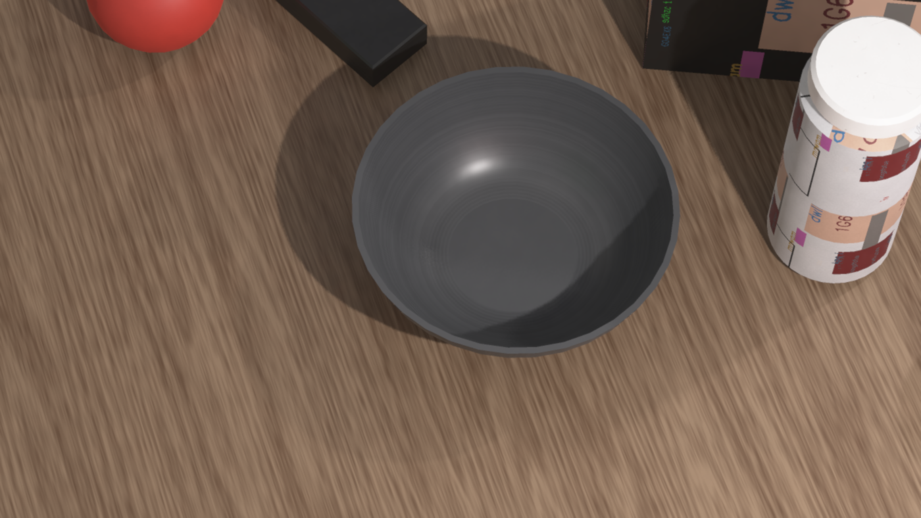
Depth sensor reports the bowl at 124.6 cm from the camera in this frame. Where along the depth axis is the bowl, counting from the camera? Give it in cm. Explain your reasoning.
Distance = 124.6 cm (given)
No estimate is needed, so the answer is 124.6 cm.
